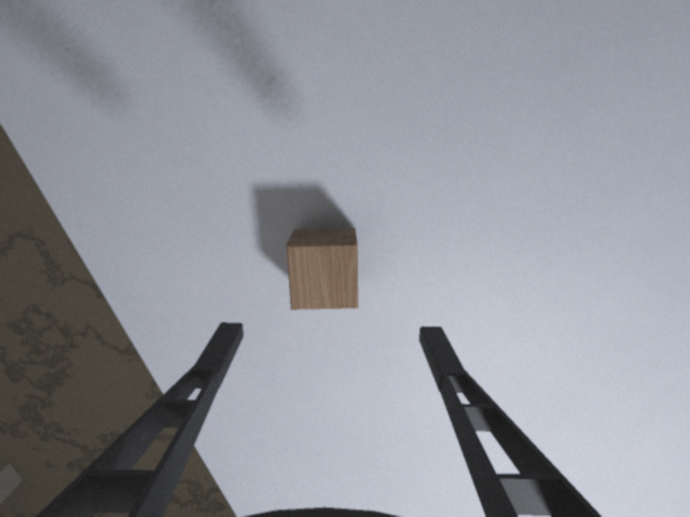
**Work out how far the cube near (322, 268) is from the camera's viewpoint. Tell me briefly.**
0.233 m from the camera.

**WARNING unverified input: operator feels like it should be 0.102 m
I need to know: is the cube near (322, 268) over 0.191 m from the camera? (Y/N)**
Y.

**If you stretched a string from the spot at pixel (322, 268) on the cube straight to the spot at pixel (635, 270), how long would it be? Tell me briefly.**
Roughly 0.225 m.

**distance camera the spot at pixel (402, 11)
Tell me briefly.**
About 0.23 m from the camera.

